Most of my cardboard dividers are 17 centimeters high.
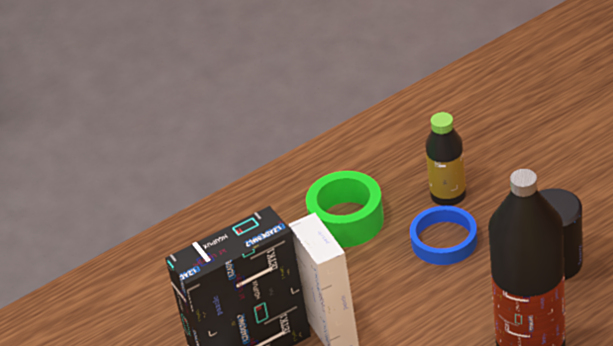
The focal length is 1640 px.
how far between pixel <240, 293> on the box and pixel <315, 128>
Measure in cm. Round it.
~153 centimeters.

